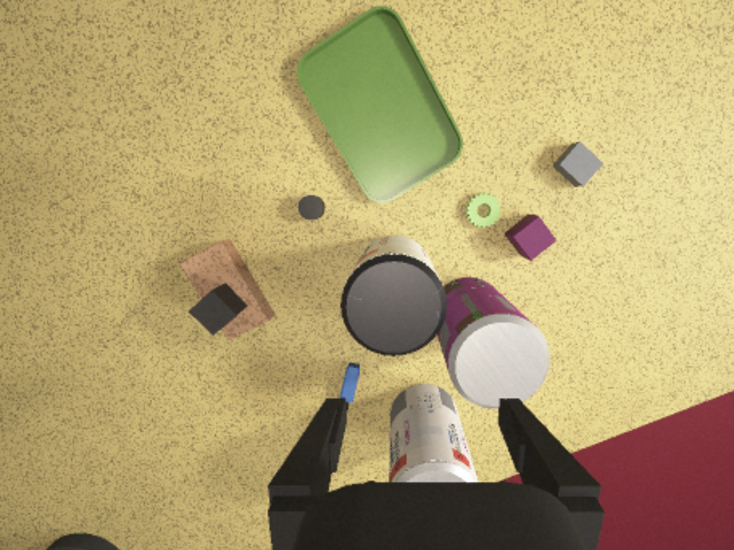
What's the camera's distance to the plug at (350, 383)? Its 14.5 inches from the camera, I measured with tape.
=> 14.5 inches.
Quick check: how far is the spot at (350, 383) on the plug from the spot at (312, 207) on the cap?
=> 6.5 inches.
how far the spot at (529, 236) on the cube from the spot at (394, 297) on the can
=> 5.9 inches.
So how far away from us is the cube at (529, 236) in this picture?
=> 12.4 inches.
